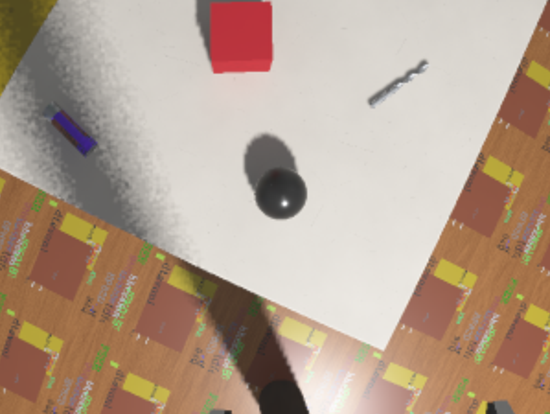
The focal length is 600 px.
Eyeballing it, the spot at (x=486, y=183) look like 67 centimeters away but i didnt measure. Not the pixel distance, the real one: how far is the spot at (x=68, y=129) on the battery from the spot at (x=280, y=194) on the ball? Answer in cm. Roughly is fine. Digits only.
17
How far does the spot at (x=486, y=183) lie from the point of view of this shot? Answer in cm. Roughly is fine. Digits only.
115
